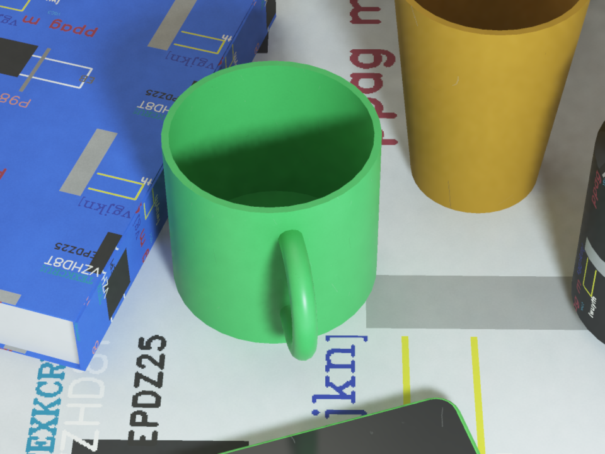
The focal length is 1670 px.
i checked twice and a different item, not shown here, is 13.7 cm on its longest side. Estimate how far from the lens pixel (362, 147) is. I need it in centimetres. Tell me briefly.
70.4 centimeters.
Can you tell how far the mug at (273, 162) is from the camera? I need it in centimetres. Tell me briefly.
About 74.3 centimeters.
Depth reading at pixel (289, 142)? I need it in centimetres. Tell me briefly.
It's 73.4 centimeters away.
